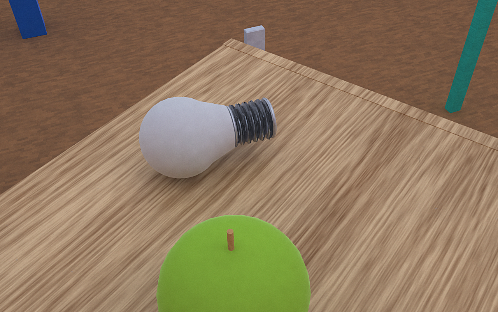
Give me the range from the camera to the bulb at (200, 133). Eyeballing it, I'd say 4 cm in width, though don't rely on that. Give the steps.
Physical span: about 3.7 cm
Opposite edges: (207, 102), (207, 167)
Span in pixels = 167 - 102 = 65 px
Focal length: about 500 px
Depth = focal length * physical span / span in pixels = 500 * 3.7 / 65 = 28.5 cm
